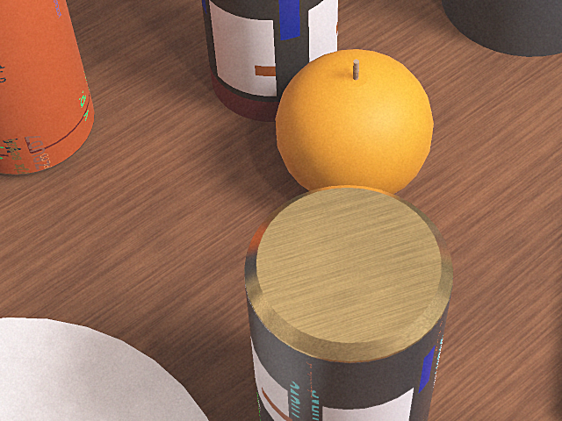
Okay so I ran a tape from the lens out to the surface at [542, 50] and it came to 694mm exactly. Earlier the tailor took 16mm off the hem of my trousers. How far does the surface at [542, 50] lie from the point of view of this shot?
694mm
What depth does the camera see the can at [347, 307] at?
415mm
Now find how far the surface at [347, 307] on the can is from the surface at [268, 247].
42mm
